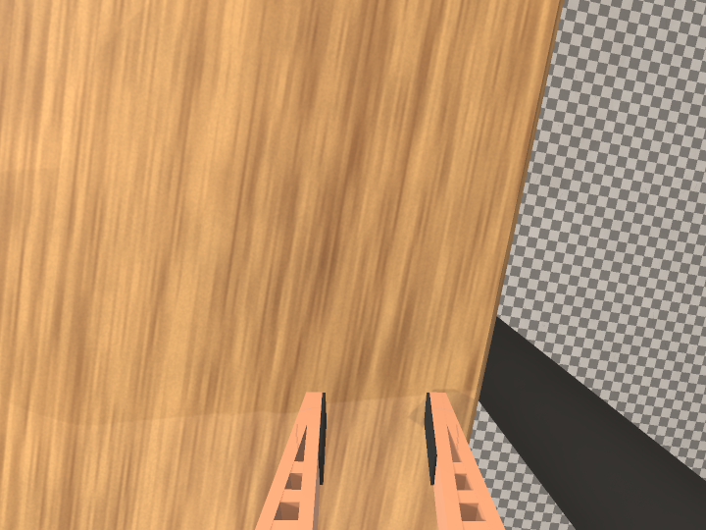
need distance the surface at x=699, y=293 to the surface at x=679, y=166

Approximately 0.227 m

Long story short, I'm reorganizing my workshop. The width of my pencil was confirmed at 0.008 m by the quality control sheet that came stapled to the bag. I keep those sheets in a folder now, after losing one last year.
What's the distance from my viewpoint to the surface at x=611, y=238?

Approximately 1.082 m

